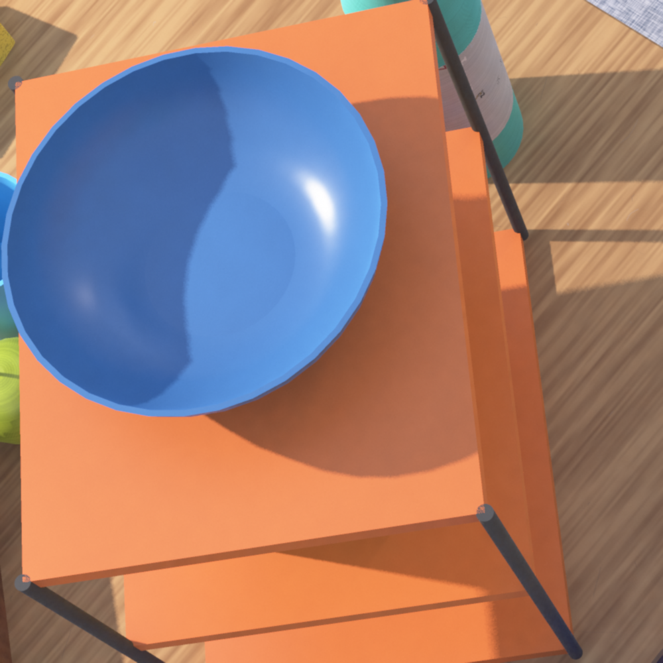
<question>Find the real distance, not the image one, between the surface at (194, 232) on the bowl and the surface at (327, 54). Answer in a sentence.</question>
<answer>They're about 11.4 cm apart.</answer>
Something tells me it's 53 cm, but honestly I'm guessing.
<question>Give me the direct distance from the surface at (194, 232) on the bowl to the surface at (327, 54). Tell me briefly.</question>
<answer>About 11.4 cm, straight-line.</answer>
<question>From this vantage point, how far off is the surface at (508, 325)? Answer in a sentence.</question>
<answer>It's 120.7 cm away.</answer>
